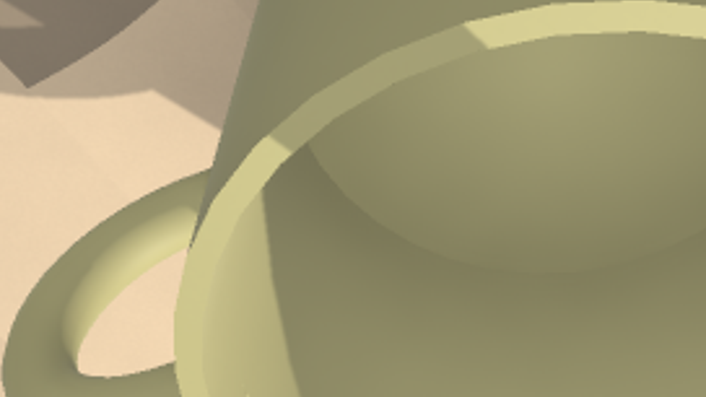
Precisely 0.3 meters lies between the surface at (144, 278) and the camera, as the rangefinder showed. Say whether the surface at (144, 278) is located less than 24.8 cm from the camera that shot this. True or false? False.
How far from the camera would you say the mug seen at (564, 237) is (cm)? ~27.8 cm.
